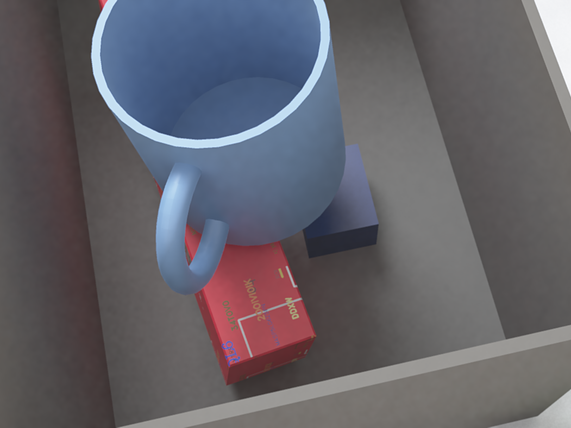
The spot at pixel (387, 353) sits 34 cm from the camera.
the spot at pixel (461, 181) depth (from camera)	36 cm
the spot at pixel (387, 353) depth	34 cm
